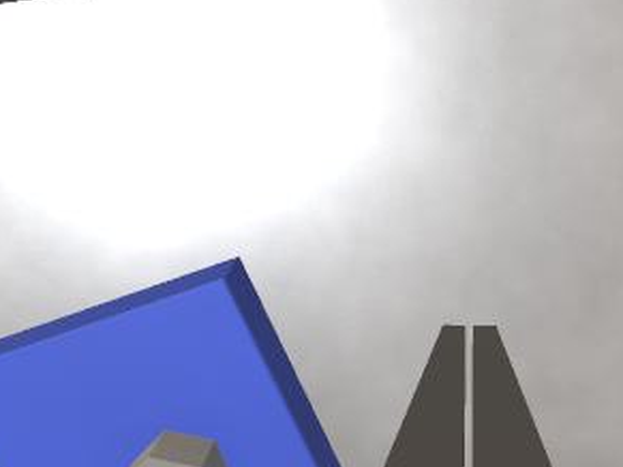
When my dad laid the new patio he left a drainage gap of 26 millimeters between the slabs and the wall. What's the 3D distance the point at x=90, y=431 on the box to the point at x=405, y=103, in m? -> 0.167m
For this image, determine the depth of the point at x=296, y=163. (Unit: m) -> 0.291m
